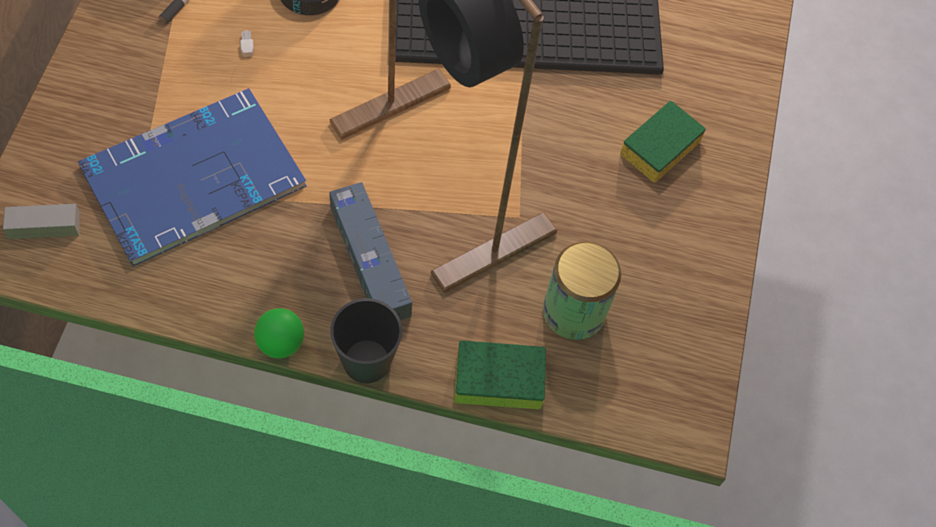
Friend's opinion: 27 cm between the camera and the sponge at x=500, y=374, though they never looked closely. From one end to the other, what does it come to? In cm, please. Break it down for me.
Distance from the camera ~ 131.3 cm
Endpoints: (455, 371), (545, 378)
Span in pixels = sqrt((545 - 455)**2 + (378 - 371)**2) = 90 px
Focal length ~ 1190 px
Physical span = distance from the camera * span in pixels / focal length = 131.3 * 90 / 1190 = 9.9 cm
